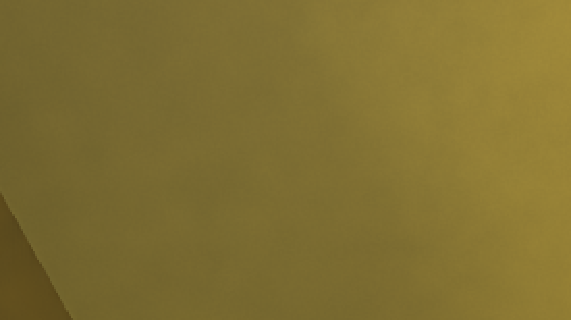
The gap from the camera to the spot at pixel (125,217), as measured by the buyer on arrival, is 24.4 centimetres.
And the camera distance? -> 24.4 centimetres
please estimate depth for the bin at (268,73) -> 23.5 centimetres
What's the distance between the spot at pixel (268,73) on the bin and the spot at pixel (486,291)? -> 7.8 centimetres
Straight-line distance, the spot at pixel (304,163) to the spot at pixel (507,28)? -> 5.7 centimetres
